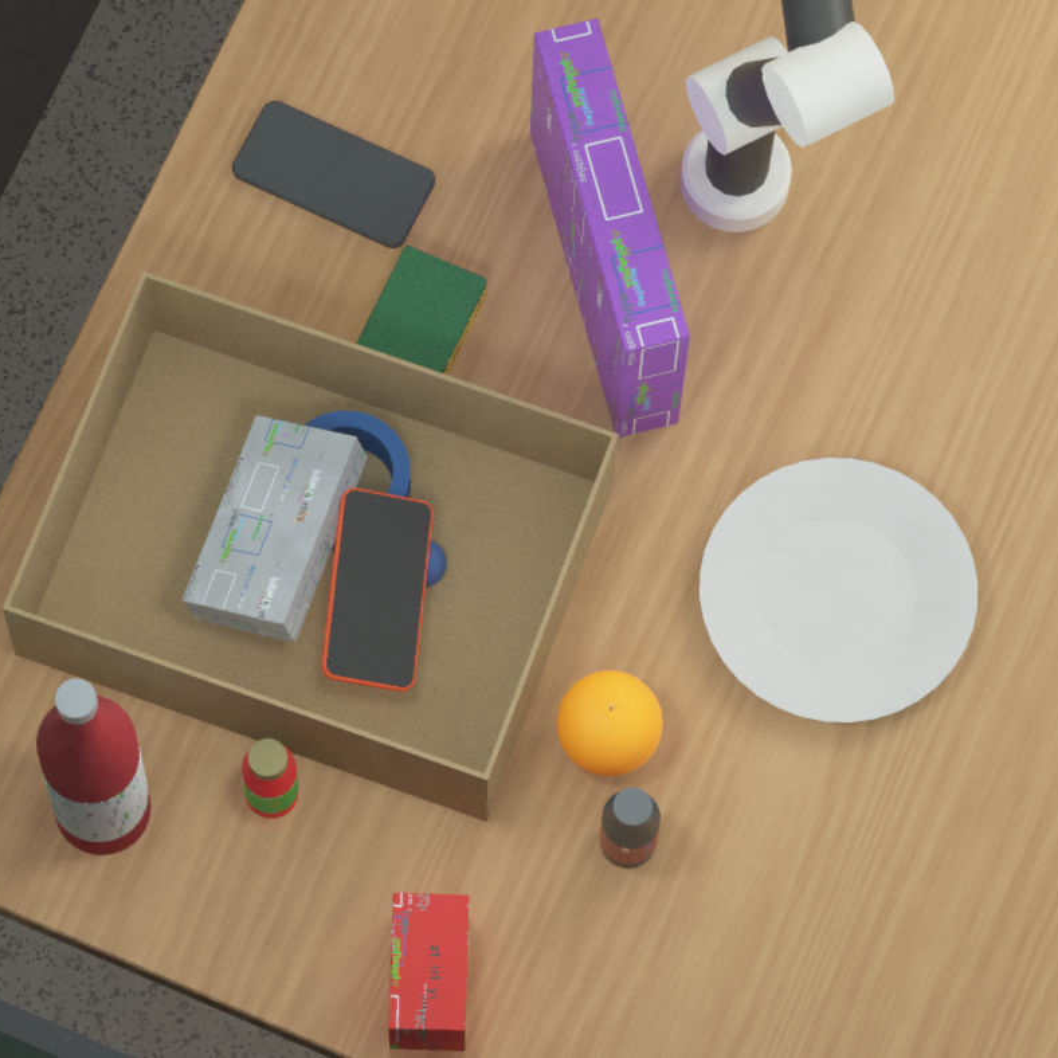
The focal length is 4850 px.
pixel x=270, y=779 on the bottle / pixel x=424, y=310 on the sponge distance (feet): 1.4
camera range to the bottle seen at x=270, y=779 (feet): 12.3
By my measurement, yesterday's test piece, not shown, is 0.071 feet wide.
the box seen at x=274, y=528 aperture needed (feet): 0.3
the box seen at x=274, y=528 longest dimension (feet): 0.6
